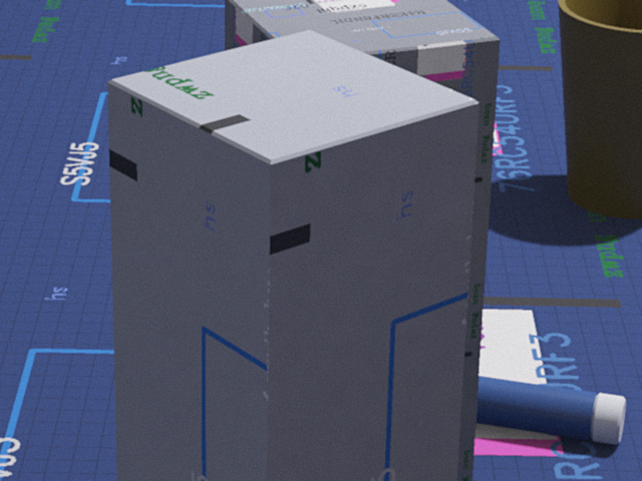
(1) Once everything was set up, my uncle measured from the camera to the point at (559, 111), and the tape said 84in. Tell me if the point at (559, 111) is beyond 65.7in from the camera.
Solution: yes
